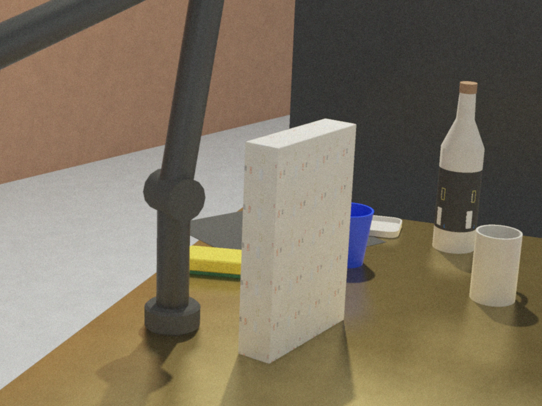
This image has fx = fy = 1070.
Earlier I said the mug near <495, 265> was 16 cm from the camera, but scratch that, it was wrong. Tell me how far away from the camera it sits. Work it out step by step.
Real size ≈ 6.9 cm
Endpoints: (473, 263), (518, 268)
Apparent size = √((518 - 473)² + (268 - 263)²) = 45 px
Depth = focal length × real size / apparent size = 1070 × 6.9 / 45 = 164.1 cm
